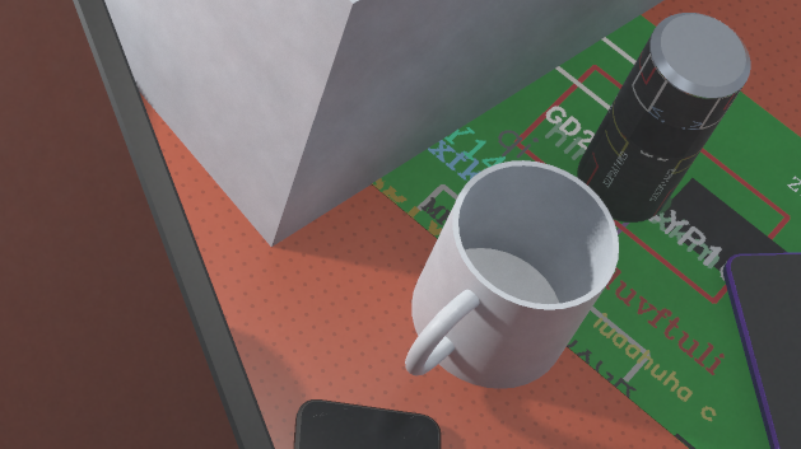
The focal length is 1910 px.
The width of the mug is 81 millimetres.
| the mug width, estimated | 81 millimetres |
